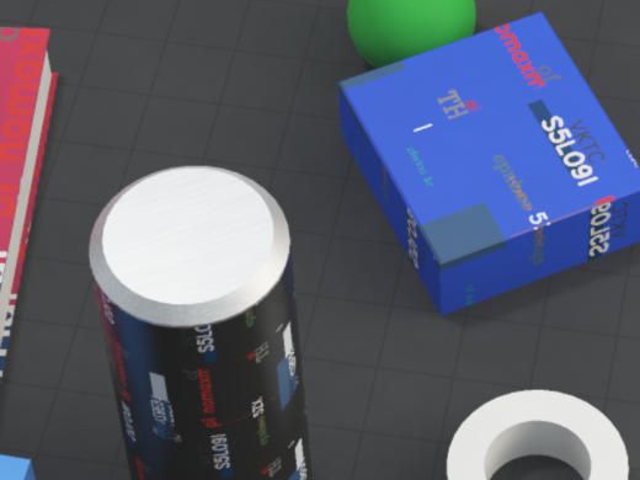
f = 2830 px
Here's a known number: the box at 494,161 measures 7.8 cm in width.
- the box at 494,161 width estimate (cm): 7.8
